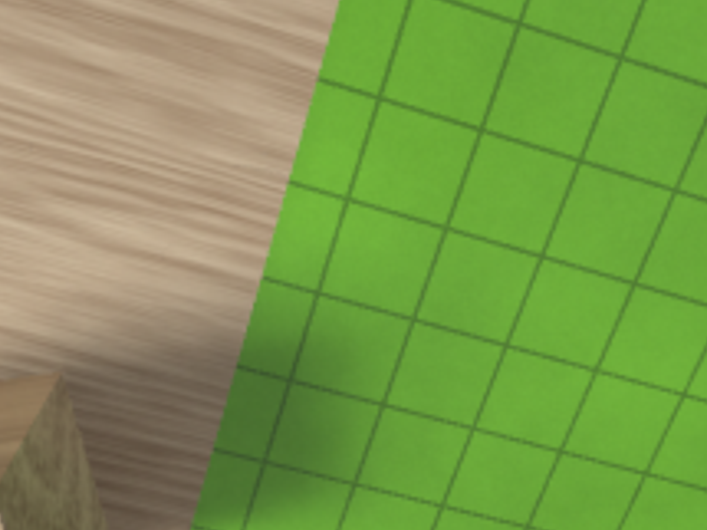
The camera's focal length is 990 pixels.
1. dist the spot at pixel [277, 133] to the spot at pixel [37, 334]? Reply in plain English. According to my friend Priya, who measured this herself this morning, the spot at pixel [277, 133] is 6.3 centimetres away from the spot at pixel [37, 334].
I get 6.3 centimetres.
